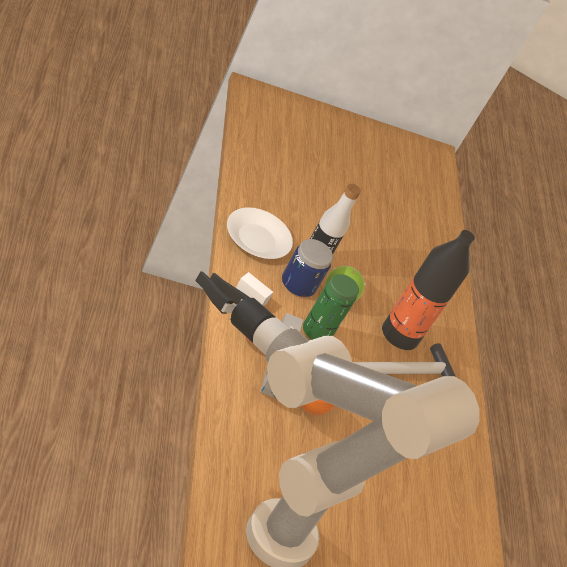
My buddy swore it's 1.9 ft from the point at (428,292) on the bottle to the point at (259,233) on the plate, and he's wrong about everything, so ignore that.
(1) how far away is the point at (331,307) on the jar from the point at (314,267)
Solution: 0.4 ft
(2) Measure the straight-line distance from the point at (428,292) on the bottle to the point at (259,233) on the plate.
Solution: 1.4 ft
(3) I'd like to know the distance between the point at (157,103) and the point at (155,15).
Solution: 1.7 ft
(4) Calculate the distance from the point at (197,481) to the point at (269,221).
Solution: 2.4 ft
